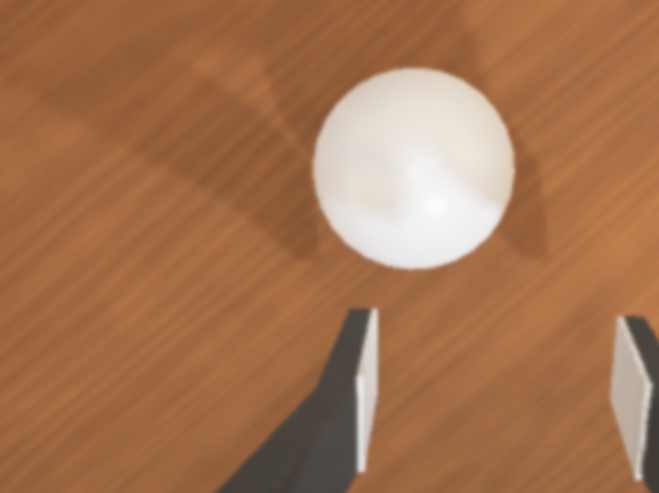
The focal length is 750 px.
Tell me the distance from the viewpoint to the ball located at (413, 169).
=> 5.5in
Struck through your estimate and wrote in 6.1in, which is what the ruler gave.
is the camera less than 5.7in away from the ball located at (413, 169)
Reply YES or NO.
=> NO
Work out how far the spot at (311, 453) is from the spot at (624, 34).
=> 5.3in
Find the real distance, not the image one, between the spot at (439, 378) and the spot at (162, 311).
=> 3in
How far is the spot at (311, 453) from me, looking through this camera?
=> 5.2in
